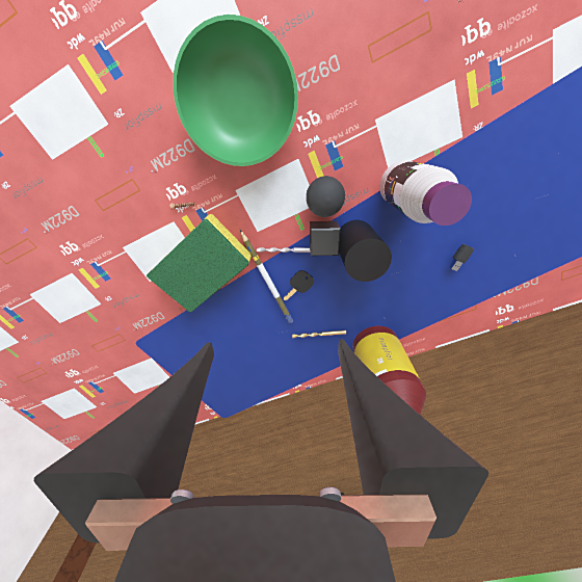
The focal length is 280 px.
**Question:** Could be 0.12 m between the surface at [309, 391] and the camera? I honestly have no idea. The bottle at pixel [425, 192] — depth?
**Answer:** Approximately 0.214 m.

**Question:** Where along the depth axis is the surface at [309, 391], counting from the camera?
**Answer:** Approximately 1.536 m.

